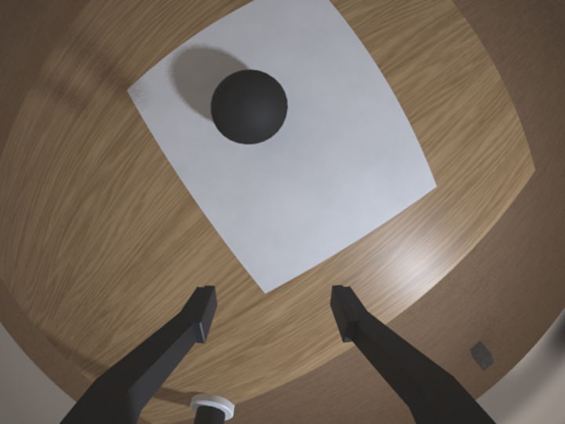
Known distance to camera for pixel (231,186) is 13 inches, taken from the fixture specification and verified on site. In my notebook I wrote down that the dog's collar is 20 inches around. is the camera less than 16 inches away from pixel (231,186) Yes.
